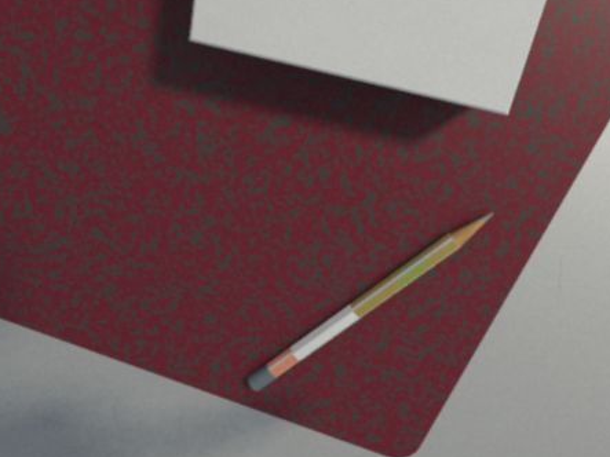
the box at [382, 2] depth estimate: 17.1cm
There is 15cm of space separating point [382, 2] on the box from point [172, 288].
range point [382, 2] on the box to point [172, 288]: 15cm
